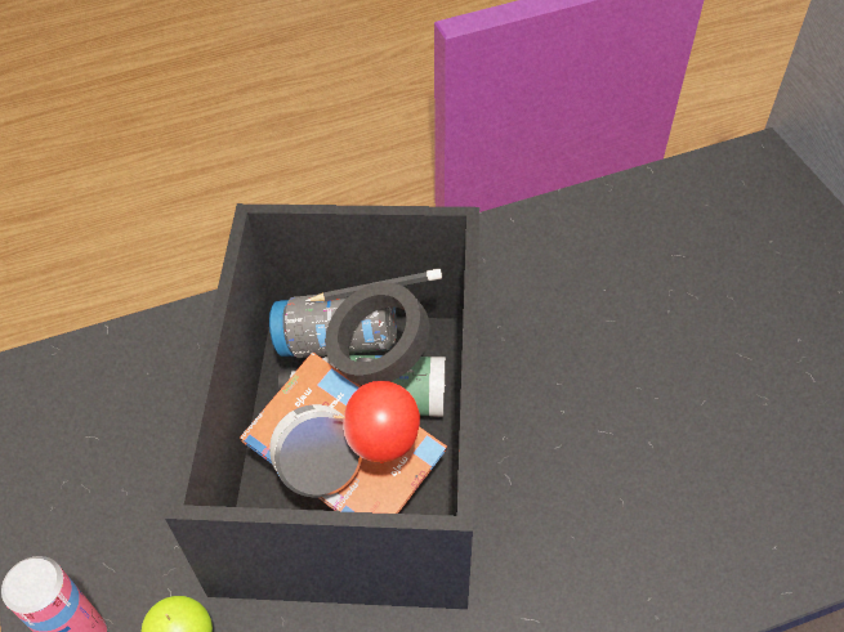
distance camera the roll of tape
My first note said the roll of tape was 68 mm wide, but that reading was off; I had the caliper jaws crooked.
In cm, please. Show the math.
True span ≈ 10.2 cm
Opposite edges: (340, 371), (414, 297)
Span in the image = √((414 − 340)² + (371 − 297)²) = 105 px
Focal length ≈ 920 px
Distance from the camera = focal length × true span ÷ span in the image = 920 × 10.2 ÷ 105 = 89.4 cm
